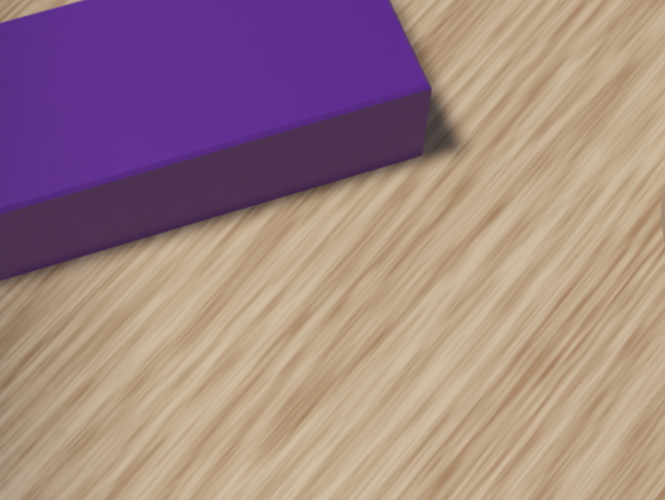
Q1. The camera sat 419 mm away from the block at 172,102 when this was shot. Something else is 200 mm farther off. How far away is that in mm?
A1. 619 mm

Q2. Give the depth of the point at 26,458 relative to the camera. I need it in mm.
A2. 408 mm

